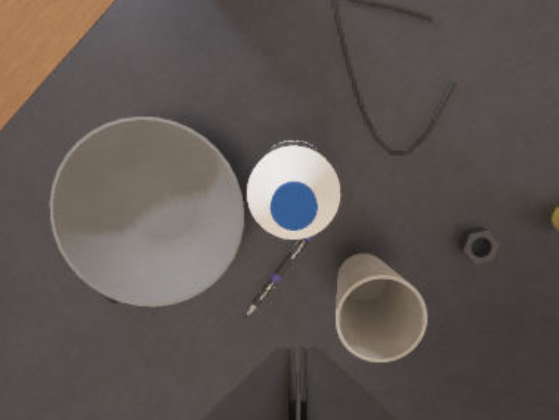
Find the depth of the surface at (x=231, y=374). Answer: 51.1 centimetres
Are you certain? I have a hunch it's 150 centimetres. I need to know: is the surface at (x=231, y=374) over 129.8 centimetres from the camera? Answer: no
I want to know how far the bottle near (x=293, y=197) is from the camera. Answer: 28.9 centimetres
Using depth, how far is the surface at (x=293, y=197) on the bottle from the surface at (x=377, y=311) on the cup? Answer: 22.3 centimetres
